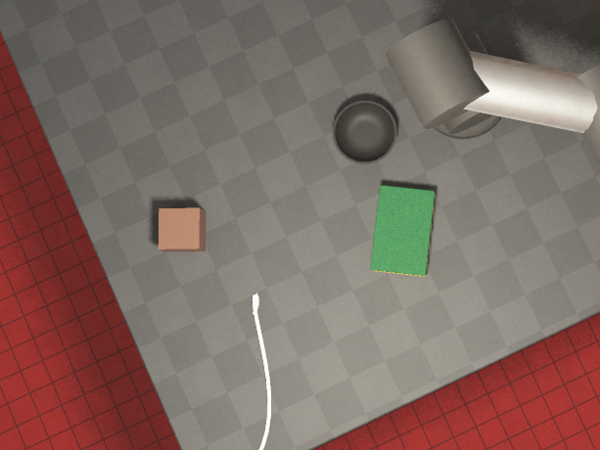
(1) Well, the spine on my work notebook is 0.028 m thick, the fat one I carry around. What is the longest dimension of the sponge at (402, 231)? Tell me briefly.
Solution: Maybe 0.11 m.
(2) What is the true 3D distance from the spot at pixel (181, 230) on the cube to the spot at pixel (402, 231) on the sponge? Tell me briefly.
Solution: ~0.29 m
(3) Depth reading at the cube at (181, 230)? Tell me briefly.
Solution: 2.11 m or so.
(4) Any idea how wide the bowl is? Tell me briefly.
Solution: About 0.08 m across.
